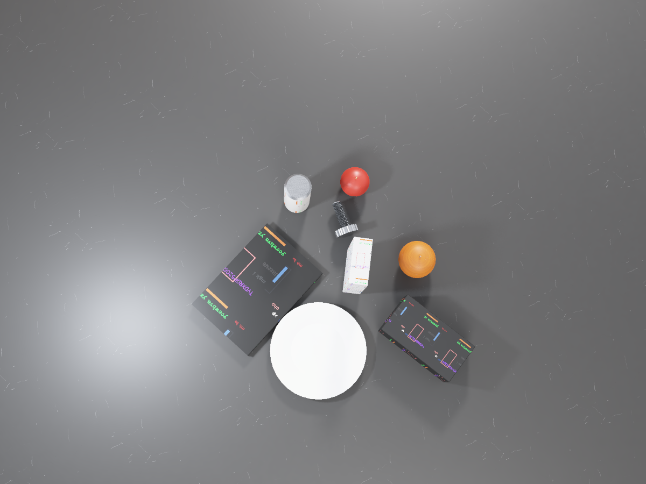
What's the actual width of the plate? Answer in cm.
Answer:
About 19 cm
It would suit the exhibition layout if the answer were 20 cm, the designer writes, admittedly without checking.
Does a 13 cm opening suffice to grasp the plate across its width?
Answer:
No
